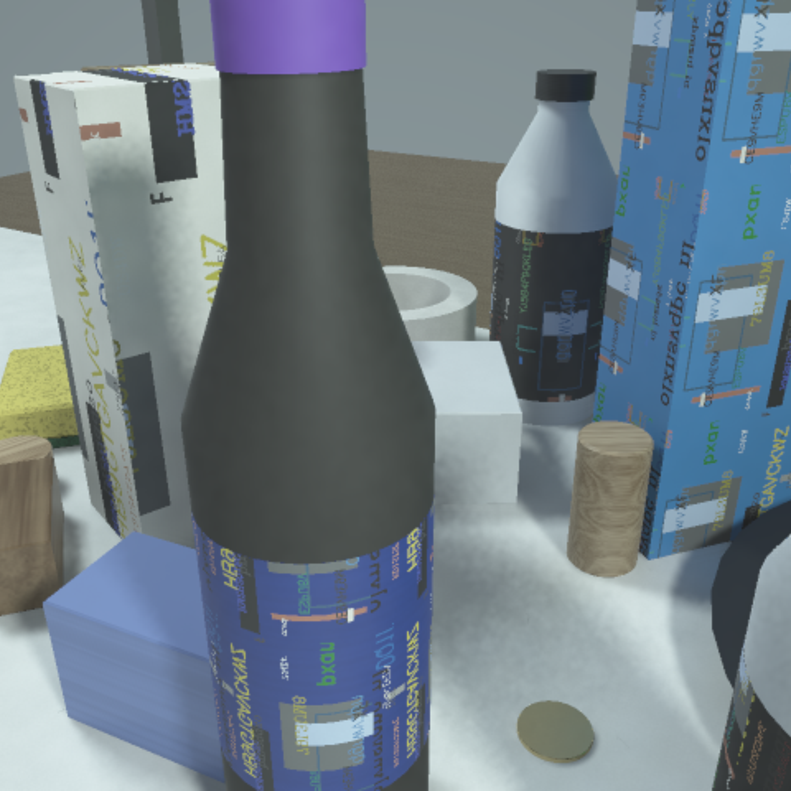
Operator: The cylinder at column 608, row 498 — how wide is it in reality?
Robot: The width across the cylinder at column 608, row 498 works out to 2.9 centimetres.
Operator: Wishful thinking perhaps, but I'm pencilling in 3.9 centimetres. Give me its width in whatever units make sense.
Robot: The cylinder at column 608, row 498 has a width of 2.9 centimetres.
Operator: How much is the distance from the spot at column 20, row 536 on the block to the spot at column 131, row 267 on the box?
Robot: Going straight from the spot at column 20, row 536 on the block to the spot at column 131, row 267 on the box covers 11.7 centimetres.
